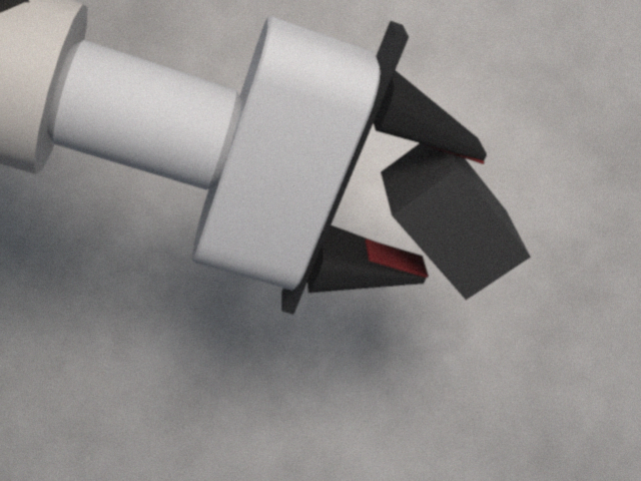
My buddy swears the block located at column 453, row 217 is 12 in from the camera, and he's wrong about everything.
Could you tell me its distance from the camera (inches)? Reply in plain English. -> Maybe 13.1 in.
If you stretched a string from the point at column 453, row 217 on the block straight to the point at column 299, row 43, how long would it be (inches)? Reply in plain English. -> That's roughly 3.6 in.
